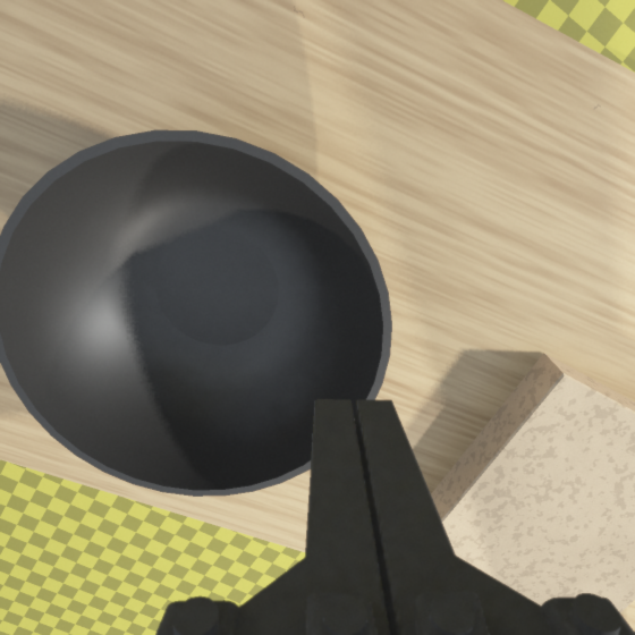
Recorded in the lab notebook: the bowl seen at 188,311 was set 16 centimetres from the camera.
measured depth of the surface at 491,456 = 17.1 centimetres
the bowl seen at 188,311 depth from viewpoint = 16 centimetres
